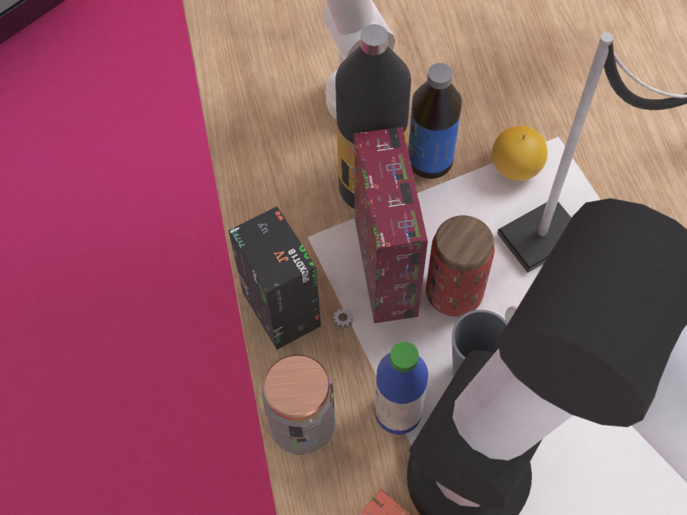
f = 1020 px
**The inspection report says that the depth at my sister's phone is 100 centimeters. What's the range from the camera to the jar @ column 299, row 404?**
Approximately 110.3 centimeters

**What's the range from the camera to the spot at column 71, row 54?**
Approximately 262.4 centimeters

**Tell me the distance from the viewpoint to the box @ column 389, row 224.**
Approximately 112.7 centimeters

